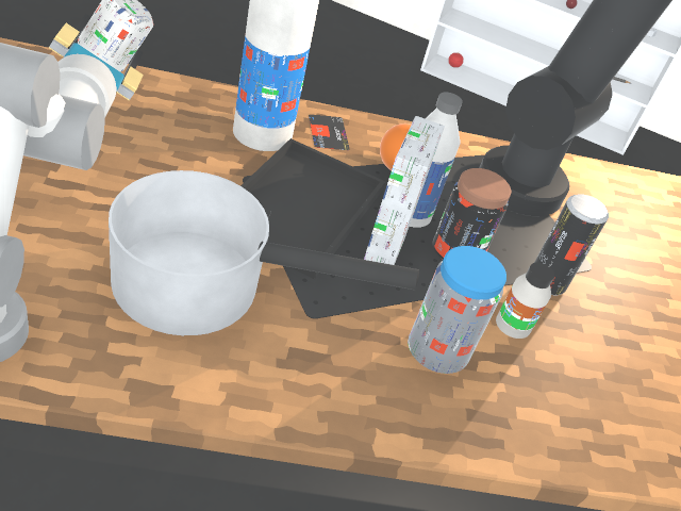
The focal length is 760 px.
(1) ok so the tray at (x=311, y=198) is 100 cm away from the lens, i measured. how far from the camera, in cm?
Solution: 100 cm.
